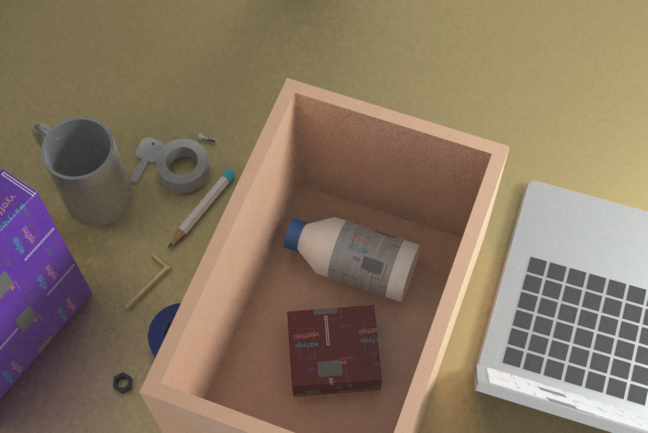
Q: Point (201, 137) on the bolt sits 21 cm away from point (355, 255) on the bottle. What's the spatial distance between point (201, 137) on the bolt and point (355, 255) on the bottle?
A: 21 cm.
